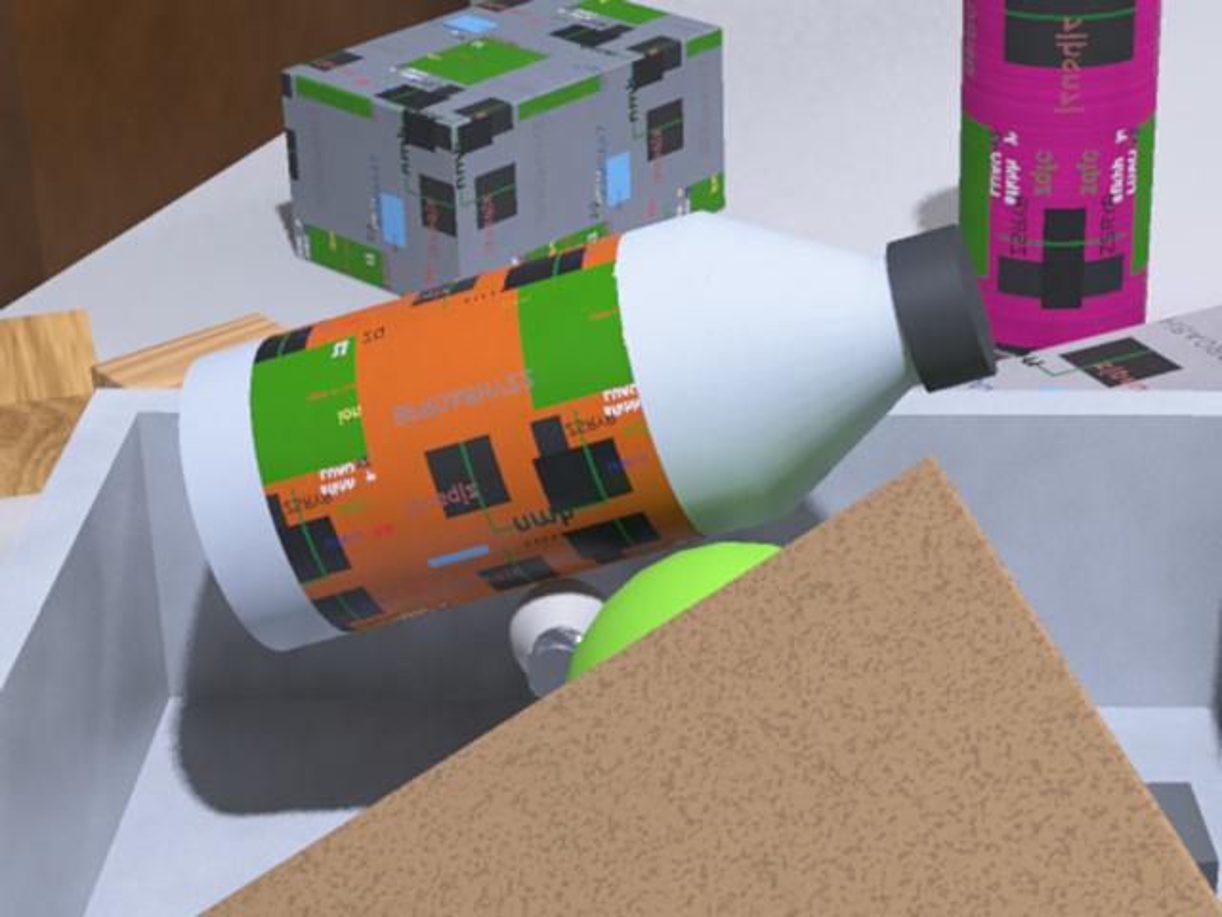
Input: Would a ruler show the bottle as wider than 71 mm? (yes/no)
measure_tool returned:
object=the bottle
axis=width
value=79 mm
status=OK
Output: yes
